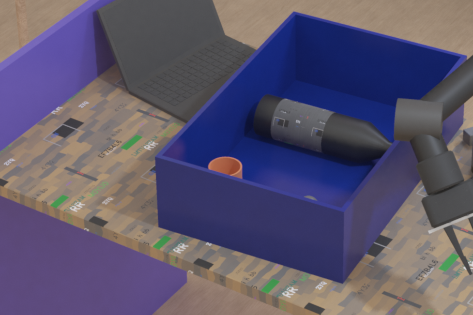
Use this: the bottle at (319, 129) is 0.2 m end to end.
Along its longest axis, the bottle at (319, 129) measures 0.2 m.
